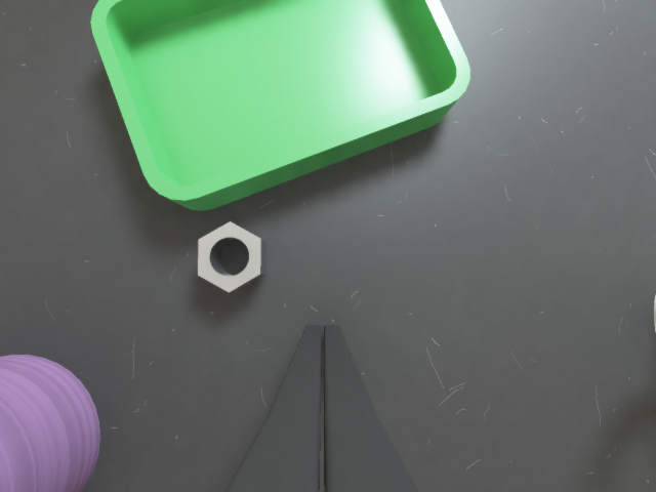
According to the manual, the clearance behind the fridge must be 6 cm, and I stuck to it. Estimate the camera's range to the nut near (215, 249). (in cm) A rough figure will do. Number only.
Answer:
12
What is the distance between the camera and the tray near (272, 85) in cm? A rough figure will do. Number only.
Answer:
14
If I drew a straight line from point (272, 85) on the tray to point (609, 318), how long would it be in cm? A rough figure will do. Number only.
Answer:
20
